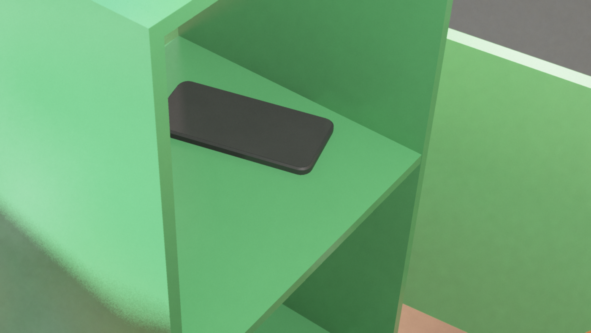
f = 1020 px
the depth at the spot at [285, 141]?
Around 32.7 inches
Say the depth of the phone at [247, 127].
Around 33.2 inches
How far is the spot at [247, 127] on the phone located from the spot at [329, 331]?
Around 12.2 inches
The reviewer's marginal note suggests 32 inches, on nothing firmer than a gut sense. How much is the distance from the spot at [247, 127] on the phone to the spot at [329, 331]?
Around 12.2 inches
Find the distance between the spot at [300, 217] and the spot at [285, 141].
Around 3.1 inches
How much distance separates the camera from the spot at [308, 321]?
Around 42.2 inches
